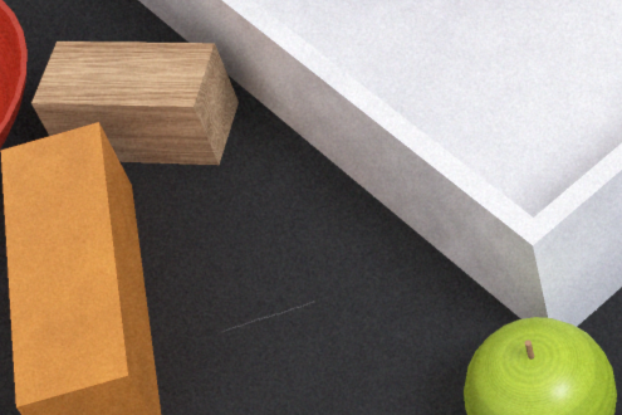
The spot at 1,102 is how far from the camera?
The depth is 833 mm.

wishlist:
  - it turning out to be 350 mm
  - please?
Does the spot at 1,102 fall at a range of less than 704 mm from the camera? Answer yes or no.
no

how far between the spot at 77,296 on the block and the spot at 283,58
They're about 141 mm apart.

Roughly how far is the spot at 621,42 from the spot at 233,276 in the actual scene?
219 mm

